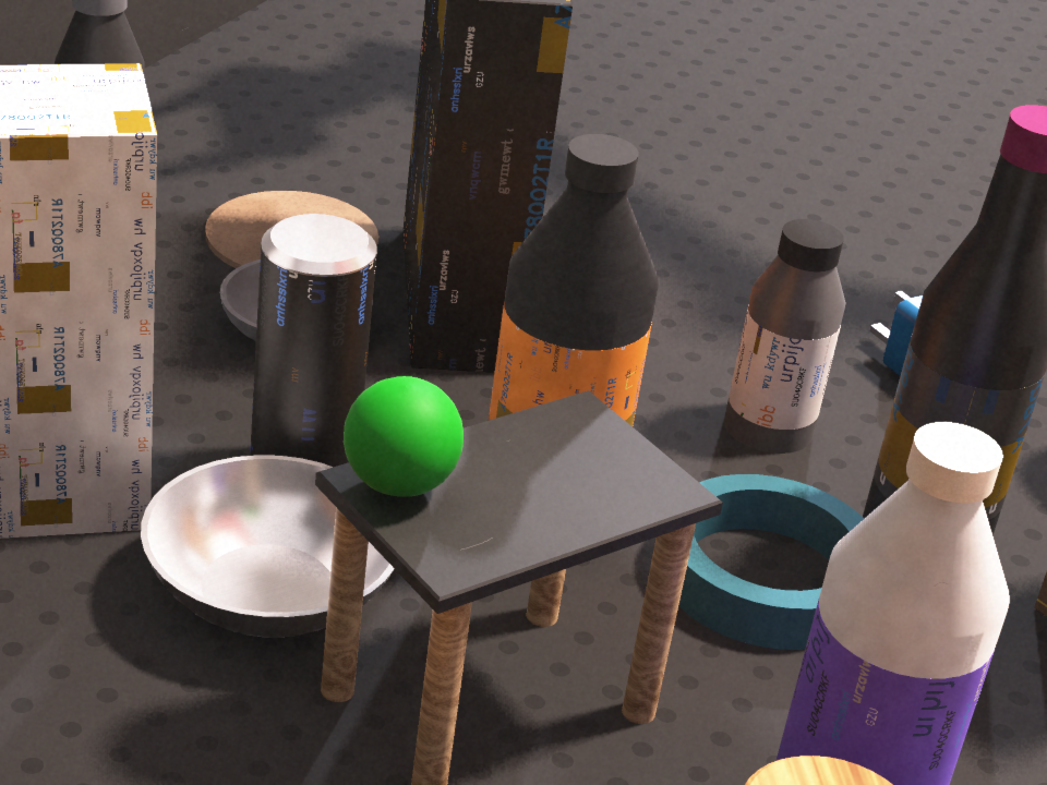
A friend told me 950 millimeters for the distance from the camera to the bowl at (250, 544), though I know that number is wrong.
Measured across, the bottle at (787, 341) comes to 46 millimeters.
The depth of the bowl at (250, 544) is 906 millimeters.
